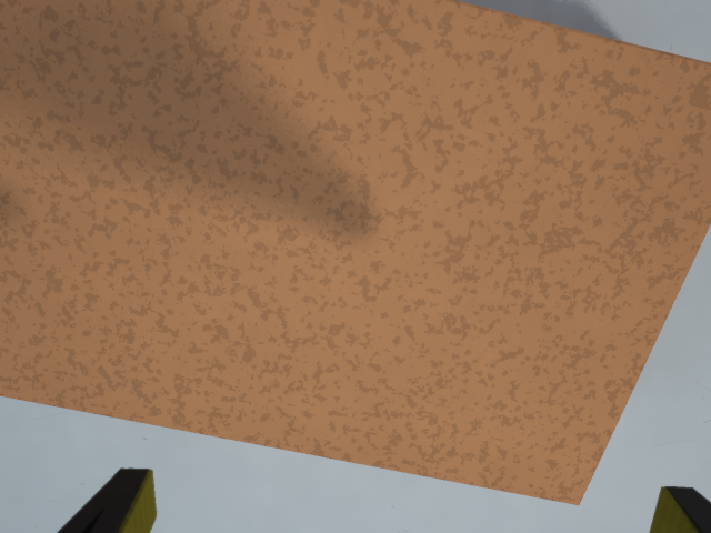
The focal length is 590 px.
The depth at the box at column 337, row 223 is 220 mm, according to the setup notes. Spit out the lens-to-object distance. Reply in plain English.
Depth: 220 mm.
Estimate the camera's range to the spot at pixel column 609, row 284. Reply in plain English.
The depth is 229 mm.
